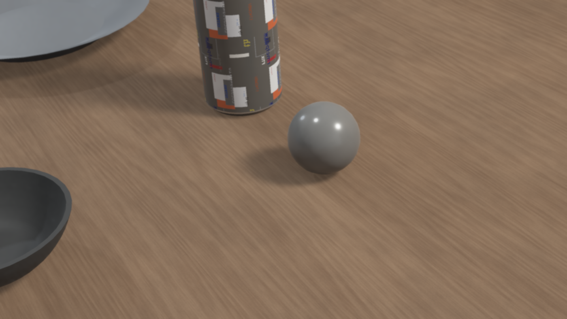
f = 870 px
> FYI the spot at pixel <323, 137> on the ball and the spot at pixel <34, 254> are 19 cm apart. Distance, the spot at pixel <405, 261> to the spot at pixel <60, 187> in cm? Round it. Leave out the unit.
21
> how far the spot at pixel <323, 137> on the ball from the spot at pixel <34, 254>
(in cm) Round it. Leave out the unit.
19
